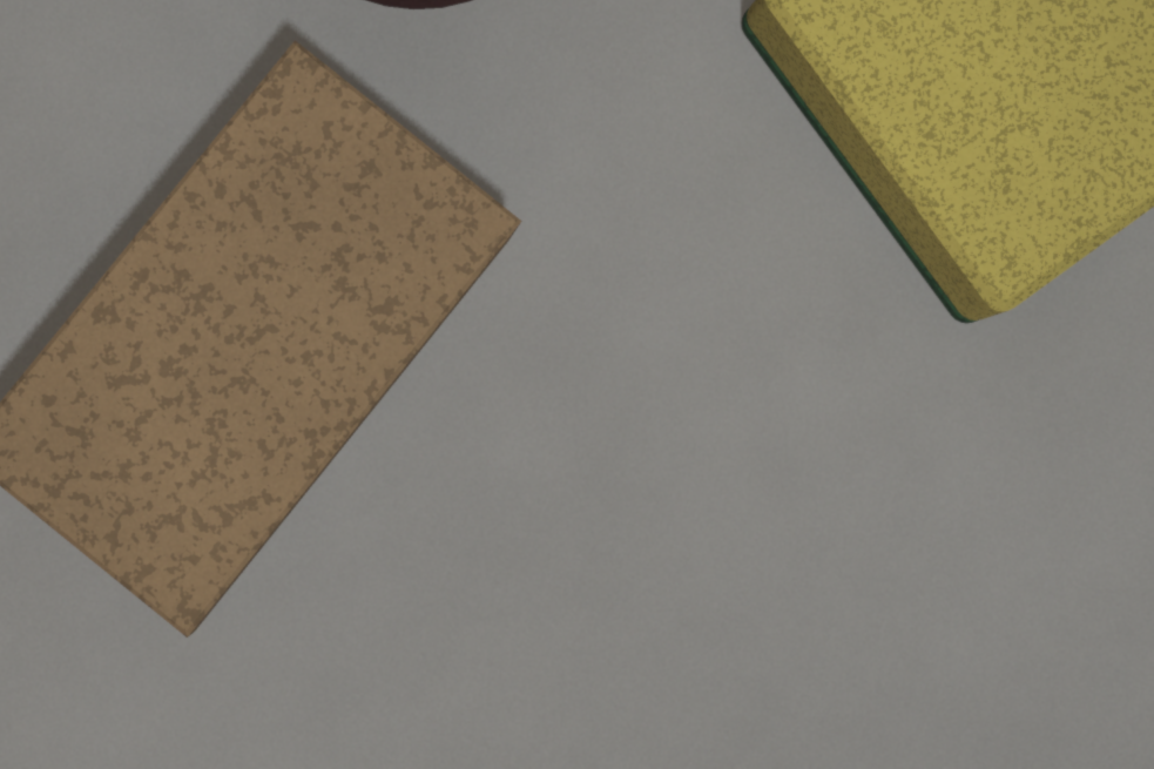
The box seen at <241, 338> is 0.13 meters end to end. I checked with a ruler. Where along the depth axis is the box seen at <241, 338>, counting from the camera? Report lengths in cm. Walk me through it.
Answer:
Real size = 13.0 cm (from the question)
Edge pixels: (73, 545), (409, 131)
Size in the image = sqrt((409 - 73)^2 + (545 - 131)^2) = 533 px
Focal length: about 2830 px
Distance from the camera = focal length * real size / size in the image = 2830 * 13.0 / 533 = 69.0 cm
